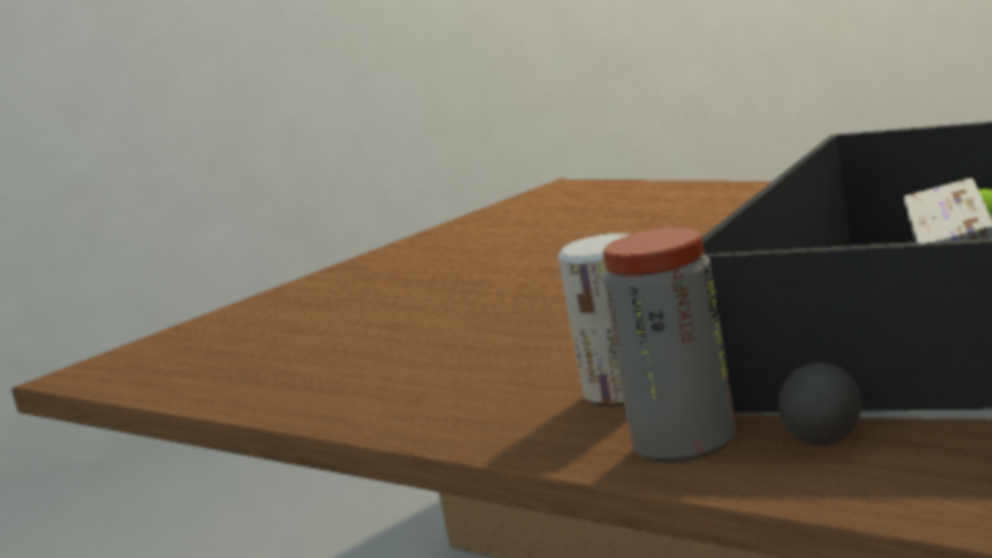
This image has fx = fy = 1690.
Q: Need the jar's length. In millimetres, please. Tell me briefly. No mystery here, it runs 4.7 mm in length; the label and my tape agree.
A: 4.7 mm can't be right. It looks like about 159 mm.
